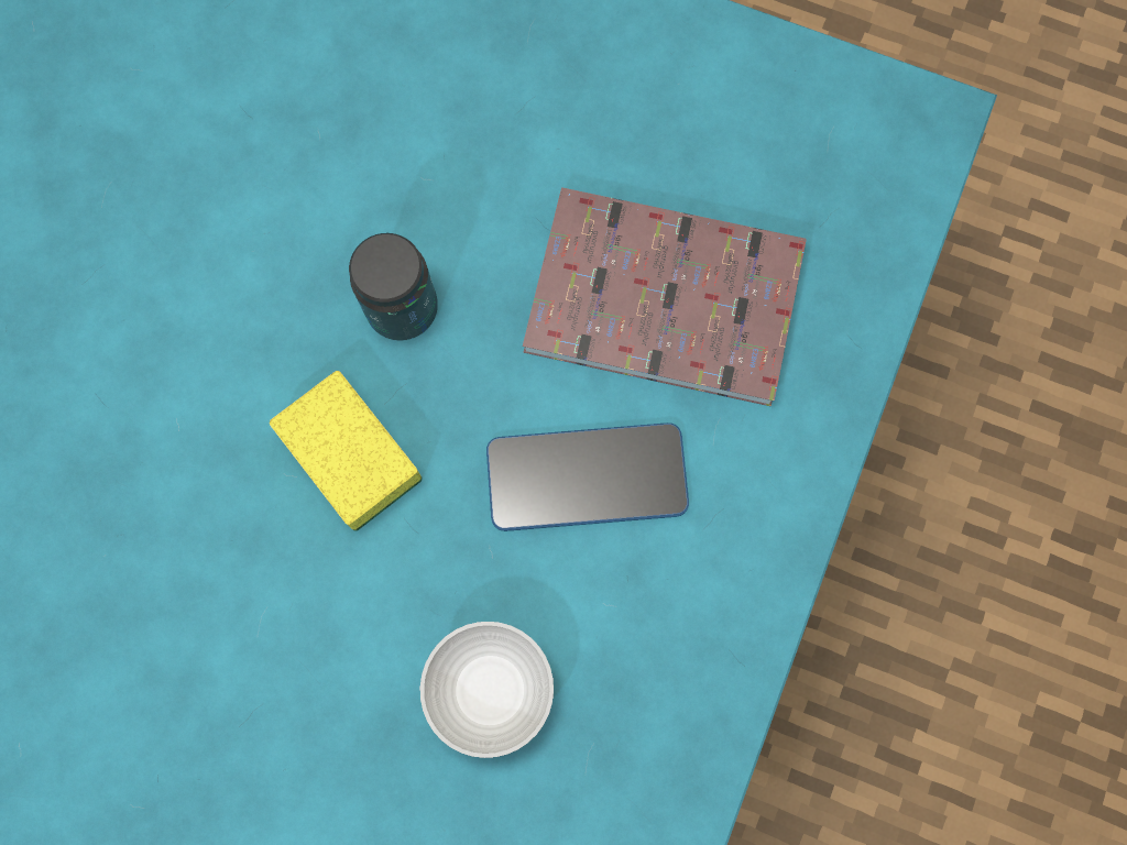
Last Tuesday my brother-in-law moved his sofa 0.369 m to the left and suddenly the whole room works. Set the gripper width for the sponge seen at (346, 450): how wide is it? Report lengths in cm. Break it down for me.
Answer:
Depth ~ 103.0 cm
Edges: (310, 477), (381, 423)
Span in pixels = sqrt((381 - 310)**2 + (477 - 423)**2) = 89 px
Focal length ~ 1300 px
True span = depth * span in pixels / focal length = 103.0 * 89 / 1300 = 7.1 cm
